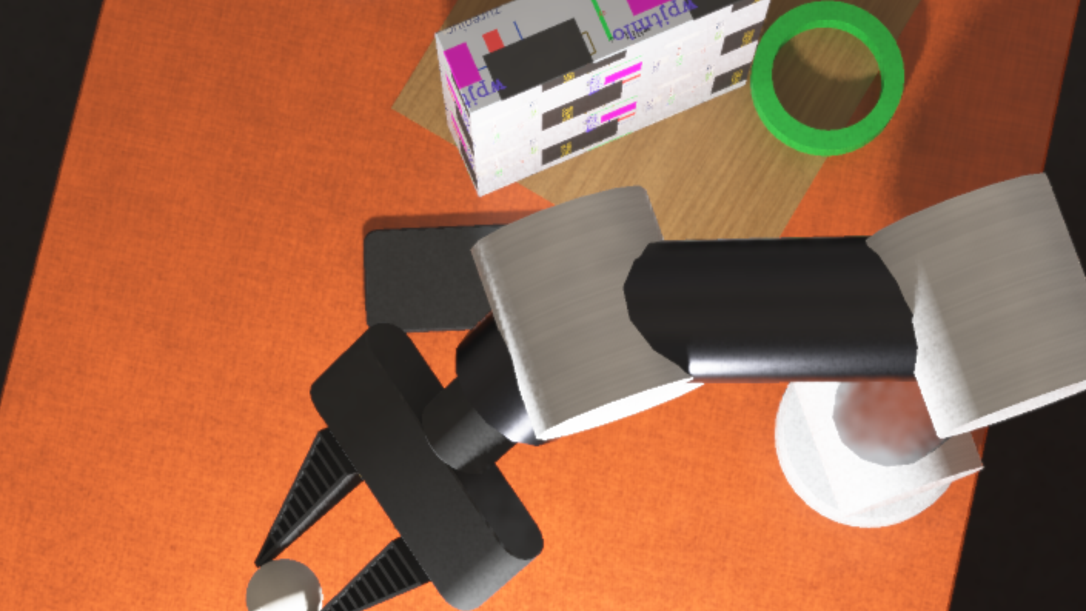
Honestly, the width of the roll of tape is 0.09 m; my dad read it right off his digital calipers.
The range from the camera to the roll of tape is 2.03 m.
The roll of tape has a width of 0.09 m.
